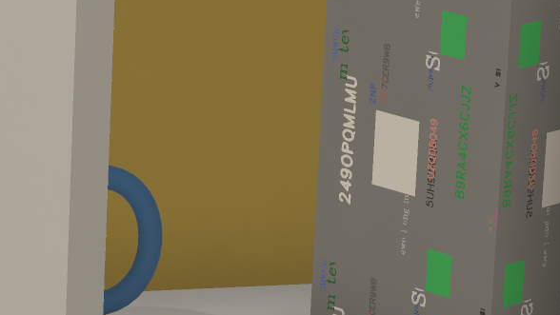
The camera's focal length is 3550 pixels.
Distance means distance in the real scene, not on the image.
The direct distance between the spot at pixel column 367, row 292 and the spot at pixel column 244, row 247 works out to 0.1 m.
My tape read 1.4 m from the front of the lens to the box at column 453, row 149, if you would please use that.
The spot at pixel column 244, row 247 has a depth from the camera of 1.5 m.
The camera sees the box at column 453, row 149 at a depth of 1.4 m.
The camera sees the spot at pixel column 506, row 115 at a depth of 1.4 m.
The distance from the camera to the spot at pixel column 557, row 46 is 1.4 m.
